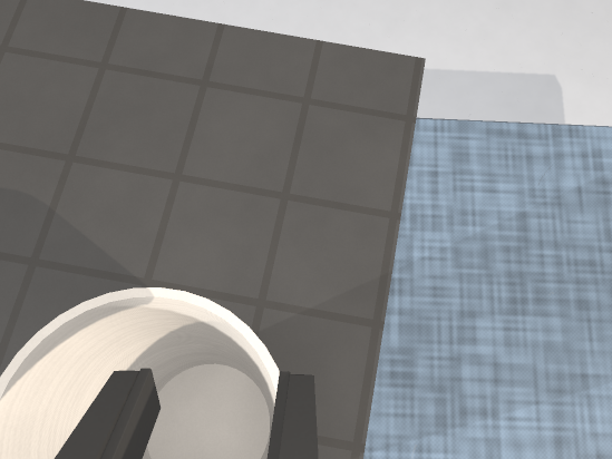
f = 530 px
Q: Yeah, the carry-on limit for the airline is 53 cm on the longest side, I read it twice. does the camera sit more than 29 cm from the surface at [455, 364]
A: no
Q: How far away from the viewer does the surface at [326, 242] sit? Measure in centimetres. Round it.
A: 27 cm
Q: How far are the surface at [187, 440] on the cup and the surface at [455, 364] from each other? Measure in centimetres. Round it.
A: 13 cm
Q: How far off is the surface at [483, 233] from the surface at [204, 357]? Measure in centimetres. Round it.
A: 15 cm
